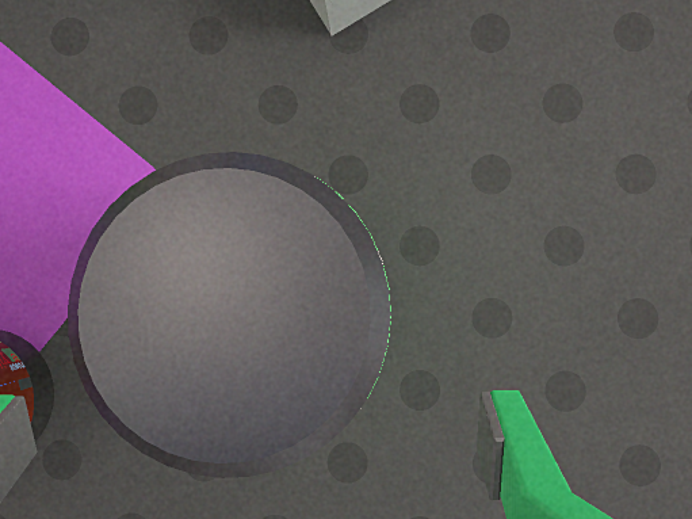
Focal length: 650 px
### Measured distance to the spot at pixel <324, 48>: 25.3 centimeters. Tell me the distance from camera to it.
25.3 centimeters

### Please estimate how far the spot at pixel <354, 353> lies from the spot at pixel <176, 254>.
about 4 centimeters

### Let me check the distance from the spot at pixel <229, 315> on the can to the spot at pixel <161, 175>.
about 3.1 centimeters

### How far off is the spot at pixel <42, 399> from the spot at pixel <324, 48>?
about 16.9 centimeters

